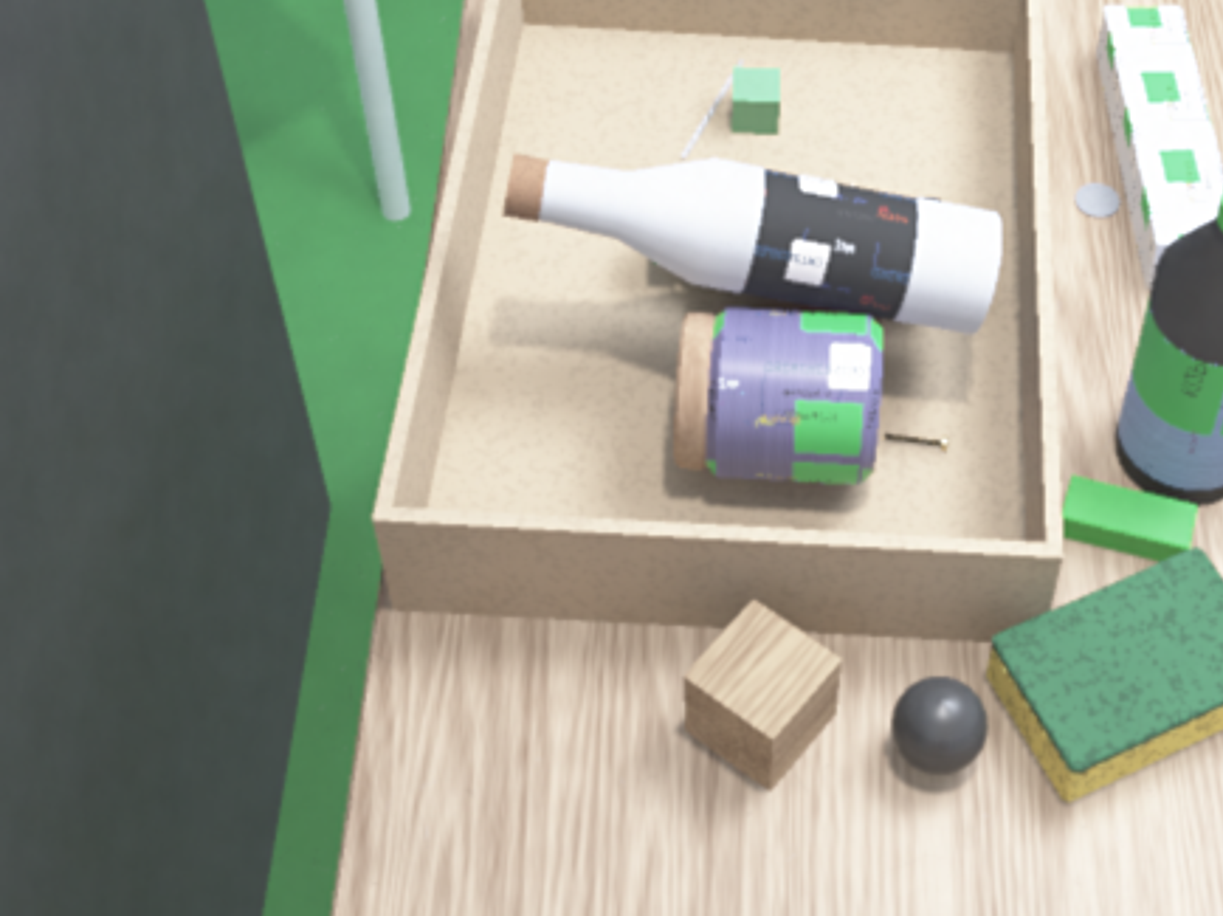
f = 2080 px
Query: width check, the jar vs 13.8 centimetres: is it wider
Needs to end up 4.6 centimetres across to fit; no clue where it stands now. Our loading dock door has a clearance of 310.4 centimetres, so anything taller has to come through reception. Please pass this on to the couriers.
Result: No
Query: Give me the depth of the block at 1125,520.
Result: 98.8 centimetres
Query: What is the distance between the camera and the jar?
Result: 95.5 centimetres
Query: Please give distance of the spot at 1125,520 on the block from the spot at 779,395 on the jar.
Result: 17.8 centimetres
